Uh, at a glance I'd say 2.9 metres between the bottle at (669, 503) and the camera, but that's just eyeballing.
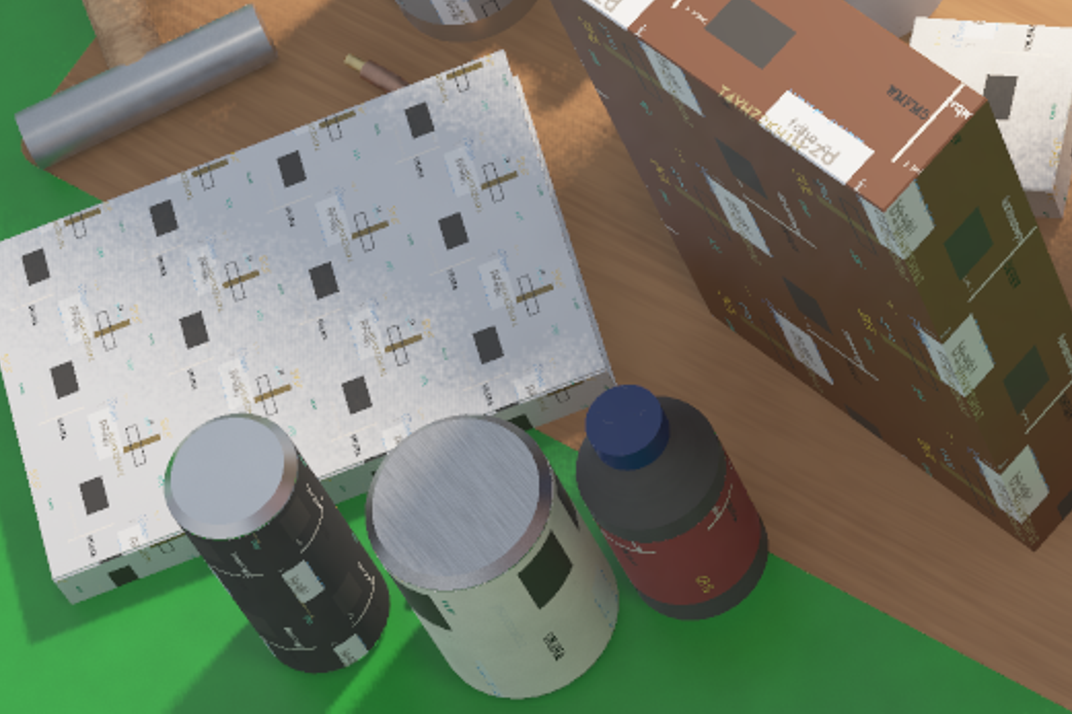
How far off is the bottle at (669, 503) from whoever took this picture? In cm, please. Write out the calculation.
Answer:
Real span ≈ 5.6 cm
Edges: (604, 536), (730, 464)
Span in pixels = √((730 − 604)² + (536 − 464)²) = 145 px
Focal length ≈ 5750 px
Depth = focal length × real span / span in pixels = 5750 × 5.6 / 145 = 222.1 cm
